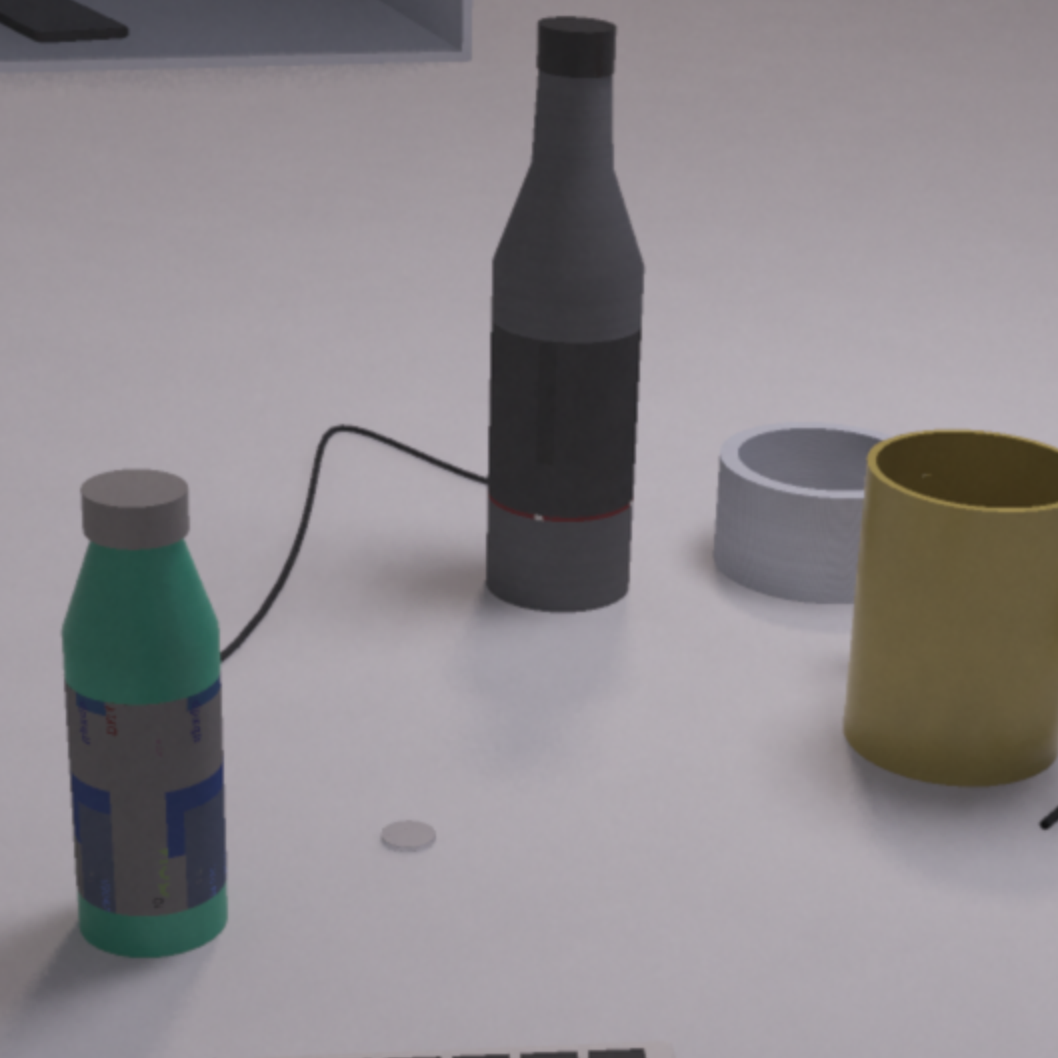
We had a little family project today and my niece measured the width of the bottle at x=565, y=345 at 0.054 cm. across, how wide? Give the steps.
0.054 cm can't be right, so I'll go by the picture.
Distance from the camera ≈ 96.1 cm
Edges: (493, 312), (641, 317)
Span in pixels = √((641 - 493)² + (317 - 312)²) = 148 px
Focal length ≈ 2460 px
Physical span = distance from the camera · span in pixels / focal length = 96.1 · 148 / 2460 = 5.8 cm
